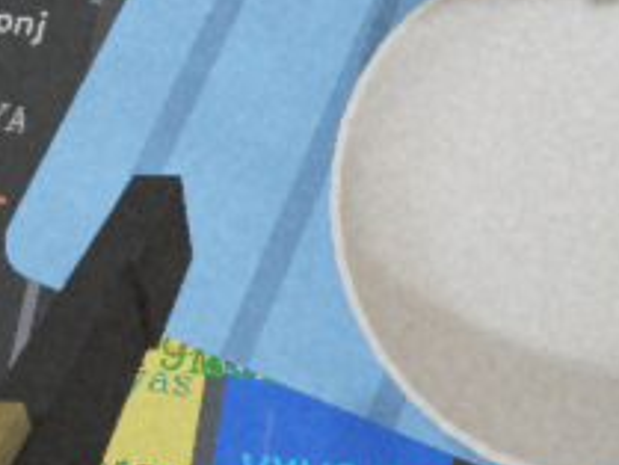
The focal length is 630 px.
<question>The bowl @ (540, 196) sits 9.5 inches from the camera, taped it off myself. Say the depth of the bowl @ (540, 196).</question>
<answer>The depth is 9.5 inches.</answer>
